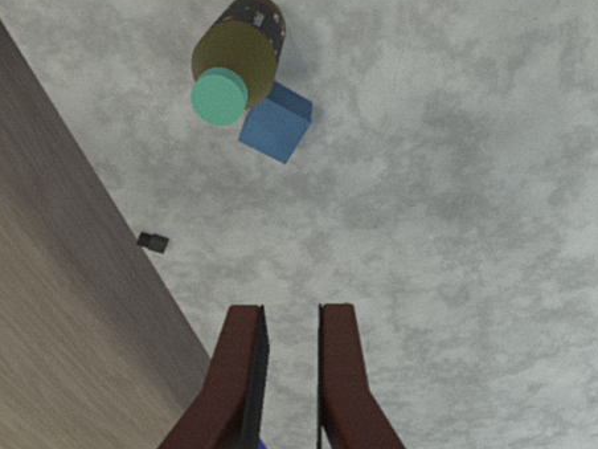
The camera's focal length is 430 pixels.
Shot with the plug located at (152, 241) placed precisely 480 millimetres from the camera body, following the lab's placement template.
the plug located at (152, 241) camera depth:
480 millimetres
